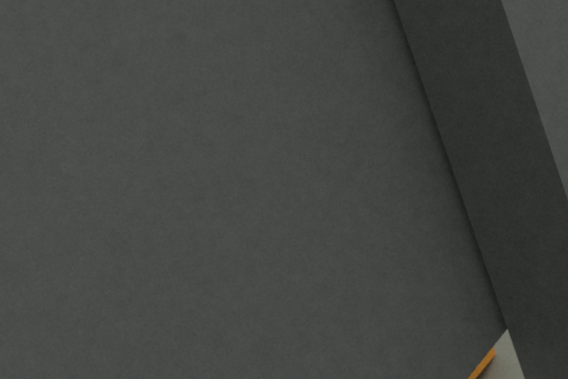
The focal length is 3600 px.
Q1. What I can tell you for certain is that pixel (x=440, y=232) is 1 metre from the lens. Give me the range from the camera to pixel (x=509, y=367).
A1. about 1.344 metres

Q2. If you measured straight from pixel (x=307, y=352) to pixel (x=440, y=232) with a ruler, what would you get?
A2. about 0.076 metres

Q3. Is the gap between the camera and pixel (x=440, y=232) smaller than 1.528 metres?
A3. yes

